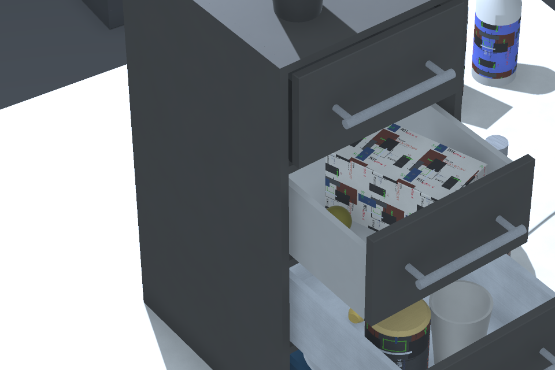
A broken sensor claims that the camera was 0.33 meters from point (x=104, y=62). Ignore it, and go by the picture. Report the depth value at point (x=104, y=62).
That's 4.51 meters.
